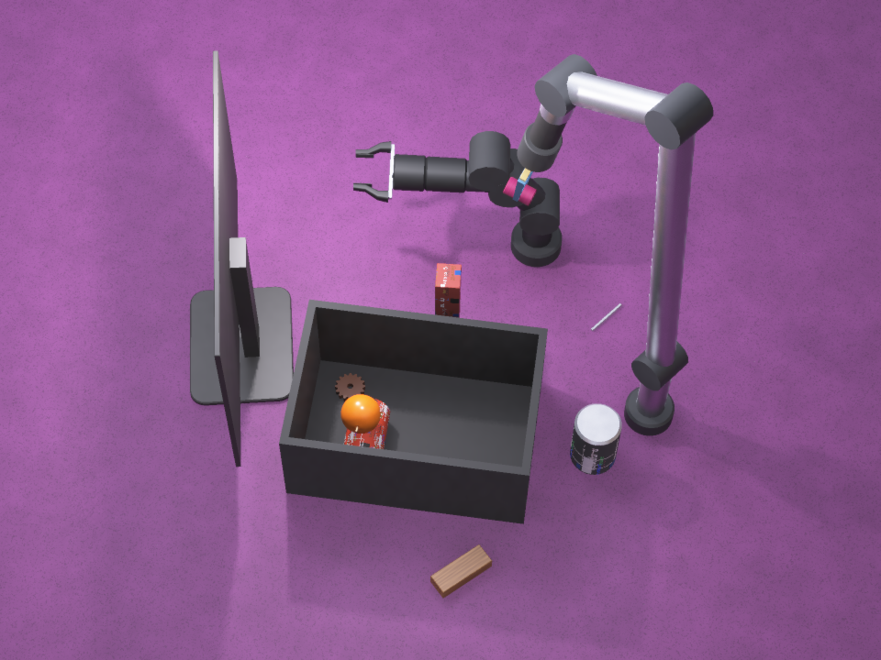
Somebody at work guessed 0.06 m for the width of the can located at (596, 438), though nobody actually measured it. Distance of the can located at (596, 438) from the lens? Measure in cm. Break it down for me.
Real span ≈ 7.1 cm
Edge pixels: (572, 434), (617, 443)
Apparent span = √((617 − 572)² + (443 − 434)²) = 46 px
Focal length ≈ 1790 px
Distance = focal length × real span ÷ apparent span = 1790 × 7.1 ÷ 46 = 276.3 cm
